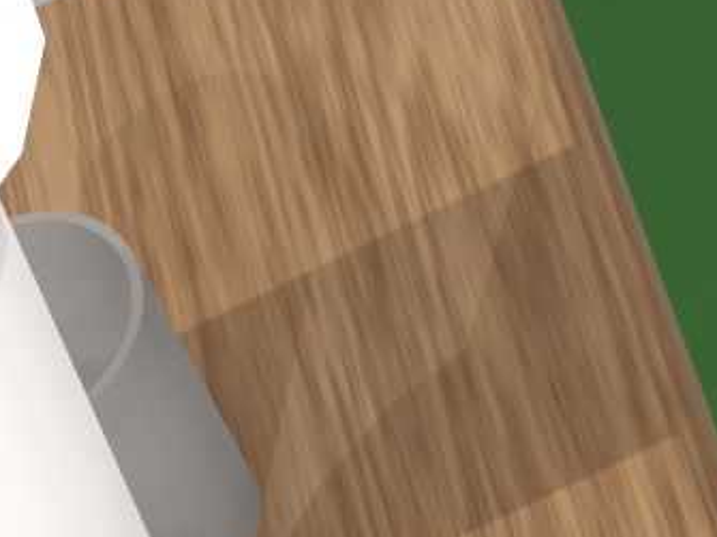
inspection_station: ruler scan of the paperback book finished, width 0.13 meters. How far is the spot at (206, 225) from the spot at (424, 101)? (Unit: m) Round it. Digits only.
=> 0.07
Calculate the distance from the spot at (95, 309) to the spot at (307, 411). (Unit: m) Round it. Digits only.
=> 0.07
